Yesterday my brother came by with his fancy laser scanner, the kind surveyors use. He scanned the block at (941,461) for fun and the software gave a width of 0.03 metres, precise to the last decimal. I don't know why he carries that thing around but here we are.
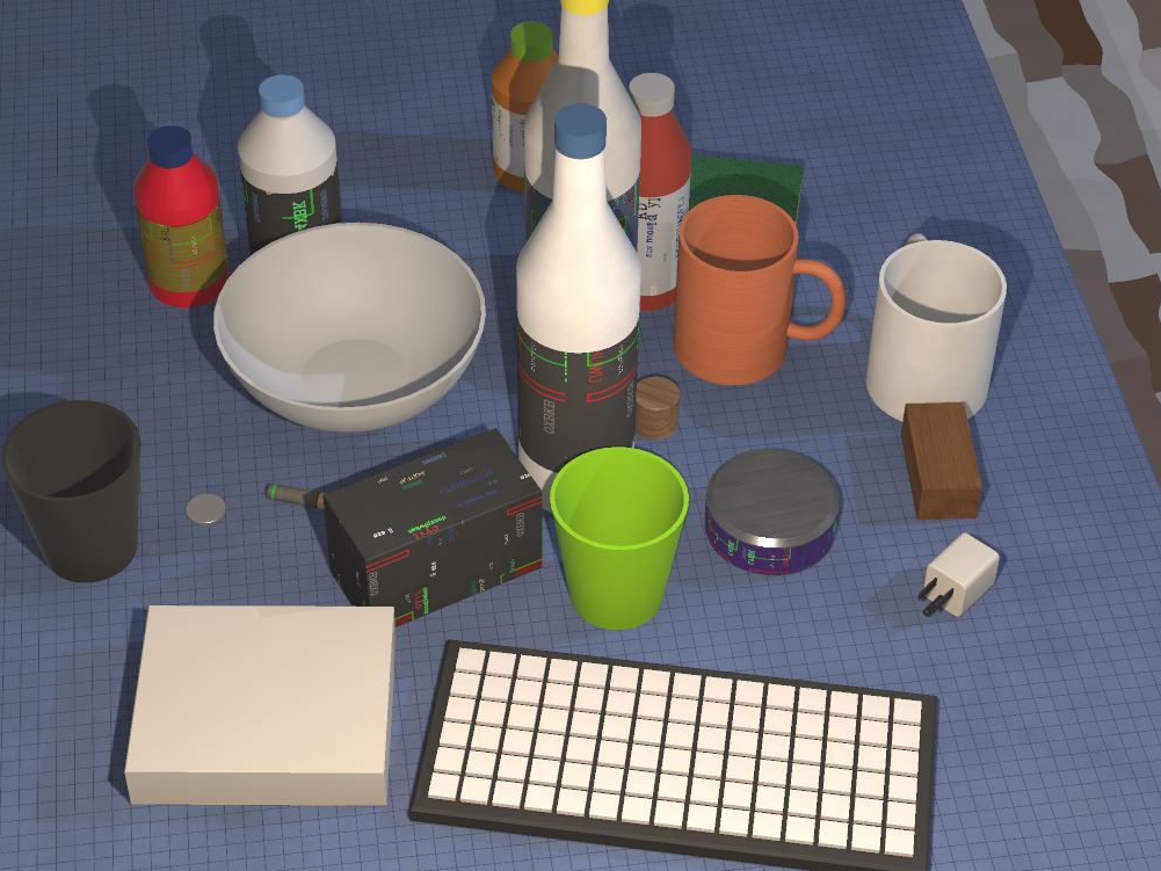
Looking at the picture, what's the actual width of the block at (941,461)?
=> It's 0.03 metres, as stated.
